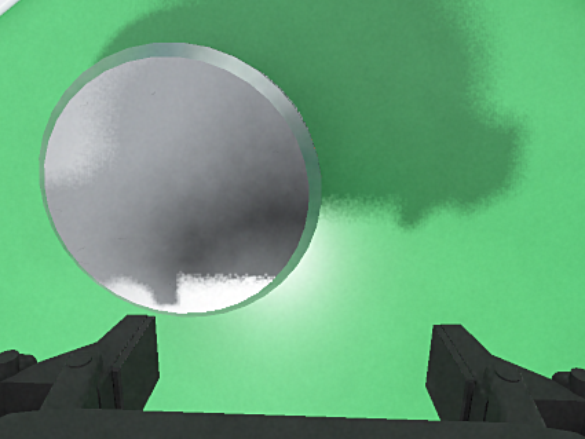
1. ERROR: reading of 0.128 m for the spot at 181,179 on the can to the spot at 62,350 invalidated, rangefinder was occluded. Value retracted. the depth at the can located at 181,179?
0.113 m
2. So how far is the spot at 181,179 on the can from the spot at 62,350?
0.113 m
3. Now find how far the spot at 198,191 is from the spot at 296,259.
0.036 m
